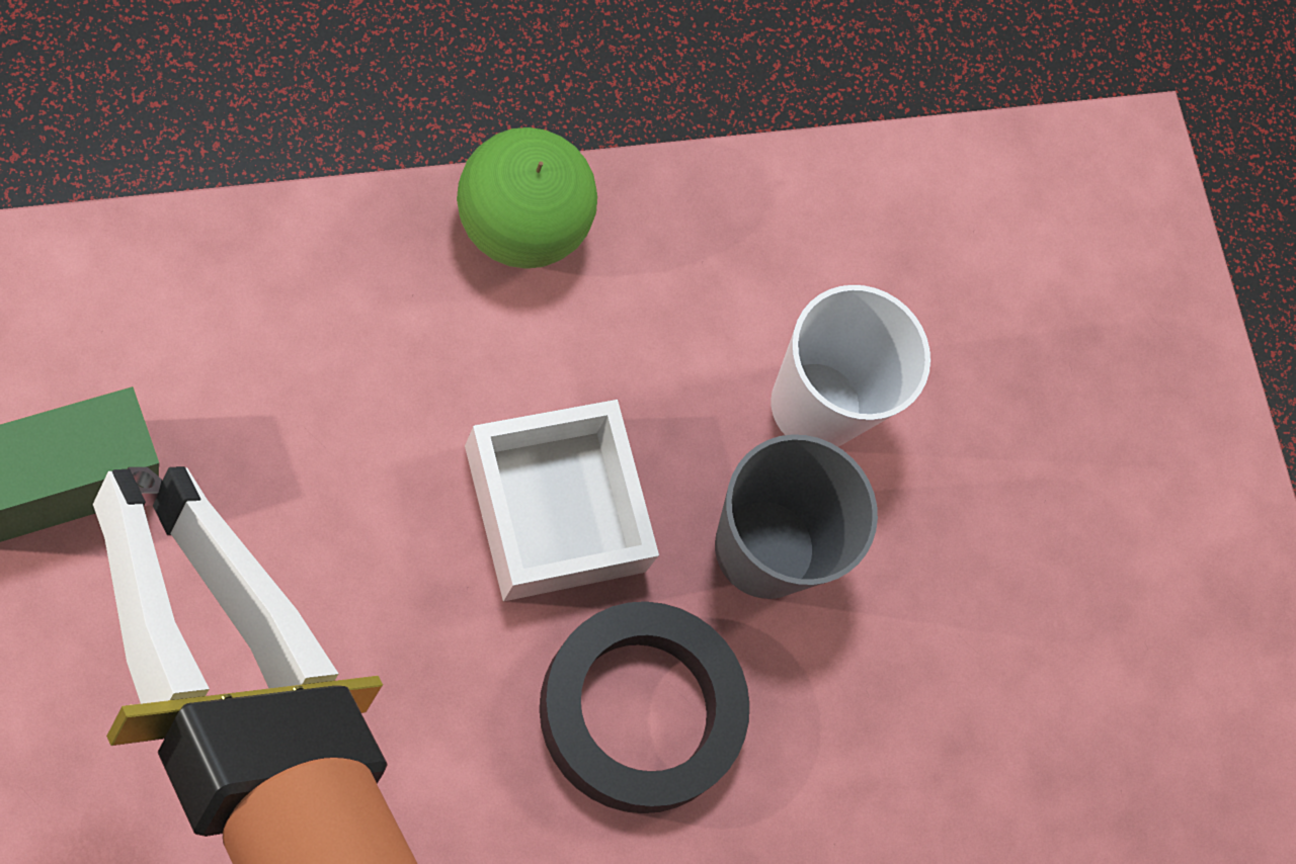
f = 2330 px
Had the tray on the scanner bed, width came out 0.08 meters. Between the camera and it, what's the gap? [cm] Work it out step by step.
True size = 8.0 cm (from the question)
Endpoints: (482, 517), (638, 479)
Size in pixels = √((638 − 482)² + (517 − 479)²) = 161 px
Depth = focal length × true size / size in pixels = 2330 × 8.0 / 161 = 115.8 cm
